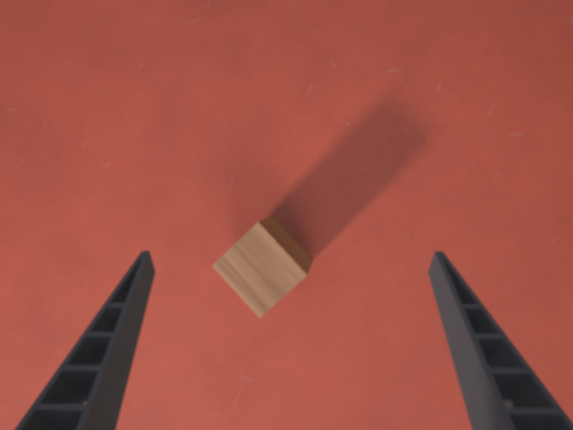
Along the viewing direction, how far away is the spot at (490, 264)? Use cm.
30.2 centimeters

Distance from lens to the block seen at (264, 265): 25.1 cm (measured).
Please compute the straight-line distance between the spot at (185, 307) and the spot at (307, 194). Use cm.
12.2 centimeters

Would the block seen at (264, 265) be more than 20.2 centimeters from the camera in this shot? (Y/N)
Y

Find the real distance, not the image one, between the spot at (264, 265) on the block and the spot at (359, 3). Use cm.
18.3 centimeters

